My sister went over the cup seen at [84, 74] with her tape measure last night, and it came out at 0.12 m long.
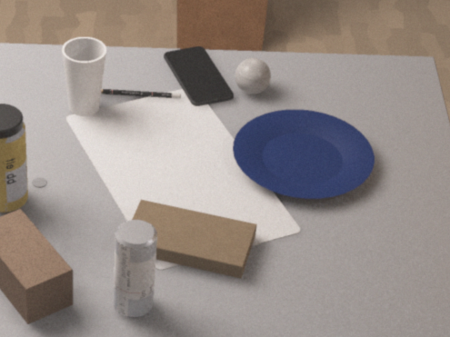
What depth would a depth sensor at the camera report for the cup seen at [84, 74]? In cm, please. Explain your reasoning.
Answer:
Physical size = 12.0 cm, as given
Edges: (84, 37), (84, 115)
Size in pixels = 115 - 37 = 78 px
Focal length ≈ 1250 px
Depth = focal length × physical size / size in pixels = 1250 × 12.0 / 78 = 192.3 cm
